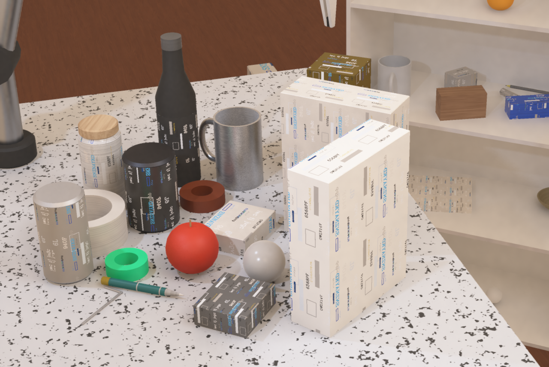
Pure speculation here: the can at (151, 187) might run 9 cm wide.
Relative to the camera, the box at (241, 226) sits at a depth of 157 cm.
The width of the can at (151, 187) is 7 cm.
